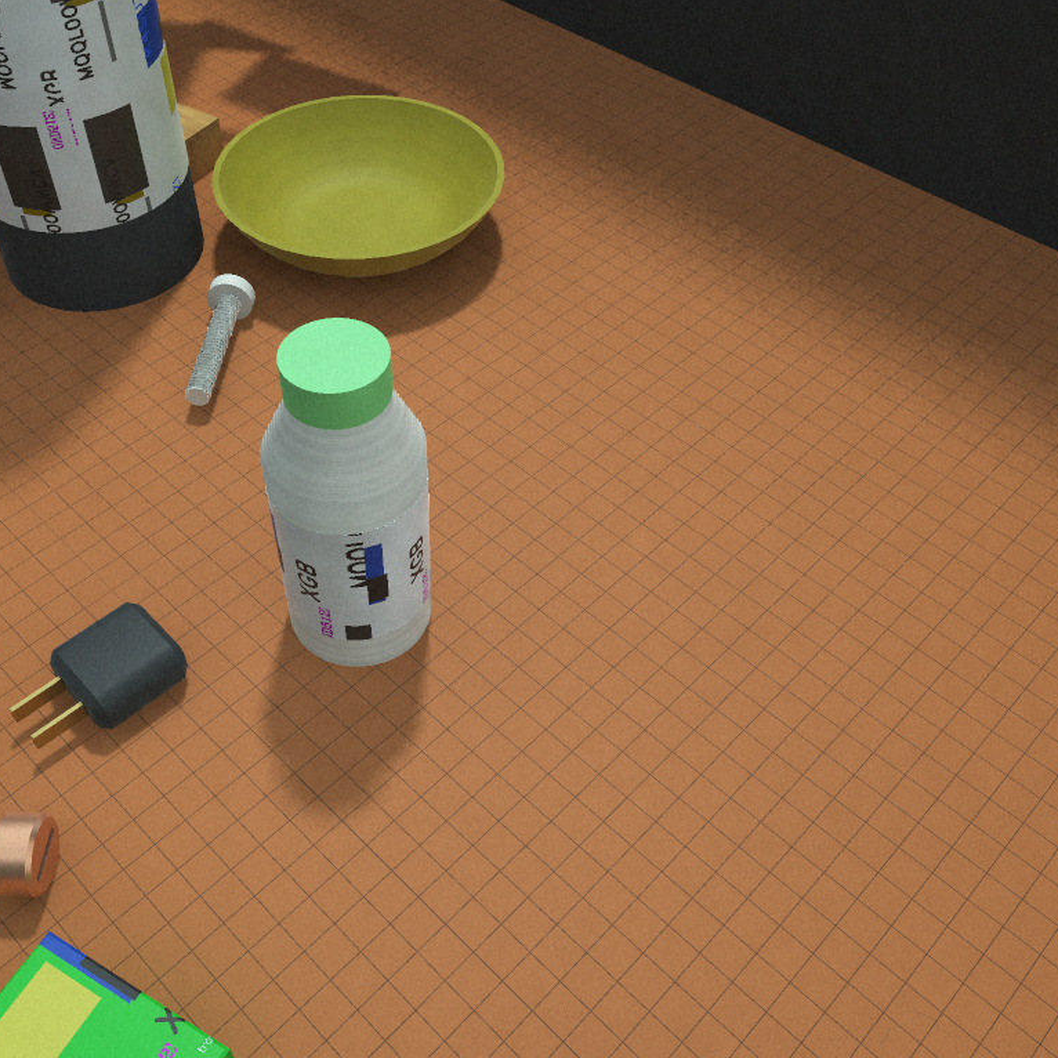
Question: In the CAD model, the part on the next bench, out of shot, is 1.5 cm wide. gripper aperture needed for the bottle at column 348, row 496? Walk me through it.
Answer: Distance from the camera: about 32.3 cm
Endpoints: (267, 496), (427, 488)
Size in pixels = sqrt((427 - 267)^2 + (496 - 488)^2) = 160 px
Focal length: about 1140 px
Real size = distance from the camera * size in pixels / focal length = 32.3 * 160 / 1140 = 4.5 cm
